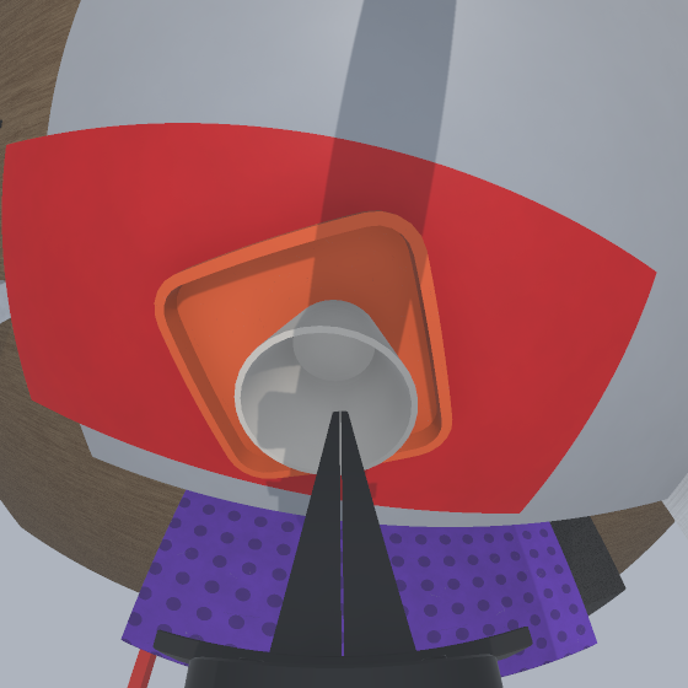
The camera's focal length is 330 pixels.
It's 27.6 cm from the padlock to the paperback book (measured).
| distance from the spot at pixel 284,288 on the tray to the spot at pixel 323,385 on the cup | 6.9 cm |
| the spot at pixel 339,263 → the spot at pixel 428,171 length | 7.8 cm |
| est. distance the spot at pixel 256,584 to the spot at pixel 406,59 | 72.3 cm |
